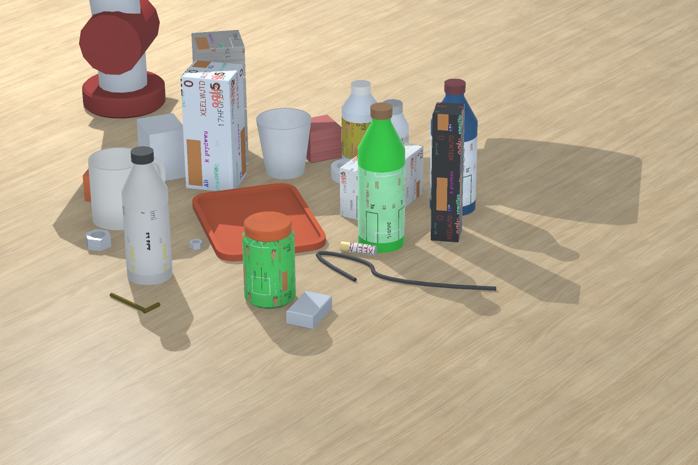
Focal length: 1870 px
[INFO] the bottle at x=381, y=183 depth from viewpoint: 8ft
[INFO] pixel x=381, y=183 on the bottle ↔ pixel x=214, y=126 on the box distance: 1ft
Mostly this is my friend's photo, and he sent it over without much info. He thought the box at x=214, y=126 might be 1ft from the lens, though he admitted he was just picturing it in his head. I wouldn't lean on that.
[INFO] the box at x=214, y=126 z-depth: 9ft
